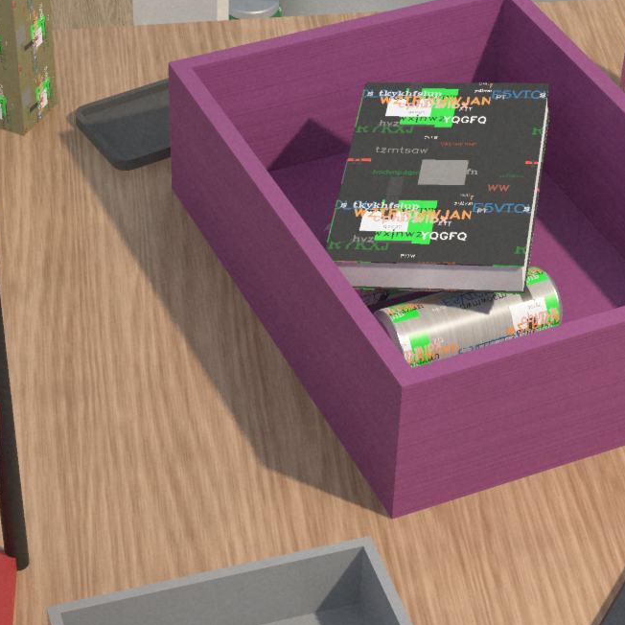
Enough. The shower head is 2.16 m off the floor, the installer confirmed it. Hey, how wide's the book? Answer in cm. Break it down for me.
Distance from the camera ≈ 138.9 cm
Opposite edges: (341, 183), (539, 189)
Size in the image = √((539 - 341)² + (189 - 183)²) = 198 px
Focal length ≈ 1930 px
True size = distance from the camera · size in the image / focal length = 138.9 · 198 / 1930 = 14.2 cm
